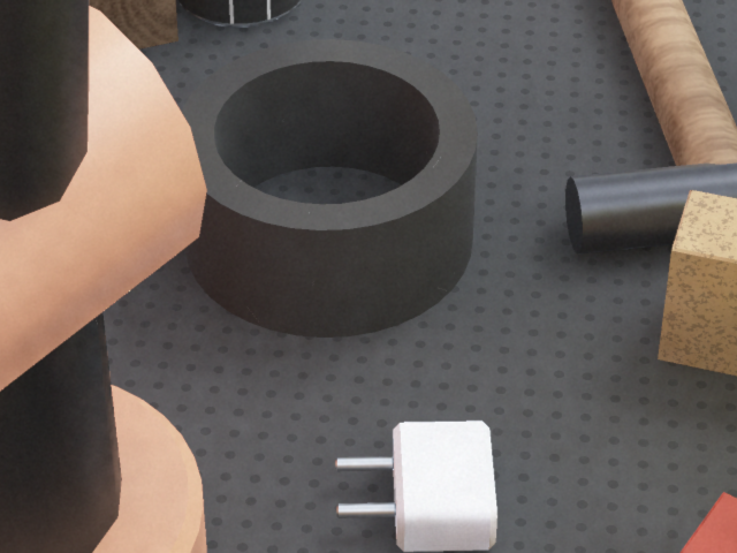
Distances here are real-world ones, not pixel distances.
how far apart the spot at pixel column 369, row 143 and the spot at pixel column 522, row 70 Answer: Around 8.5 centimetres.
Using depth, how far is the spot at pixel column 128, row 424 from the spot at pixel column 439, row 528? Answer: Around 9.8 centimetres.
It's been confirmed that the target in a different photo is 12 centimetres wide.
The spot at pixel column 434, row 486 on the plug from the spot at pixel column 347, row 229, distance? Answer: Around 9.2 centimetres.
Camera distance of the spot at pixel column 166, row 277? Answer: Around 75.7 centimetres.
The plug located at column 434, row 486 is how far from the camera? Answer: Around 66.3 centimetres.
